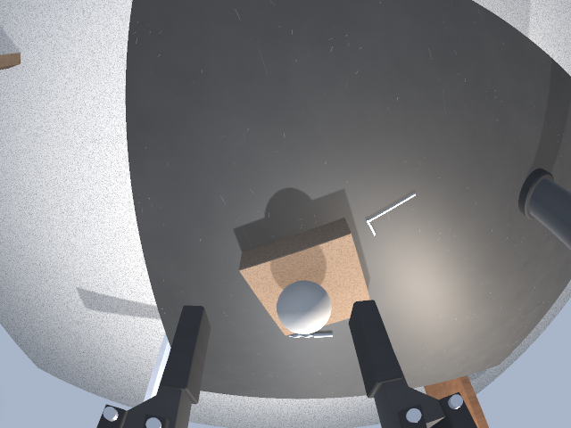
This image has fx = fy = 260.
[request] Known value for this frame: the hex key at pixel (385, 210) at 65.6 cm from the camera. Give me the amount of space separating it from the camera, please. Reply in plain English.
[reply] The camera is 65.6 cm from the hex key at pixel (385, 210).
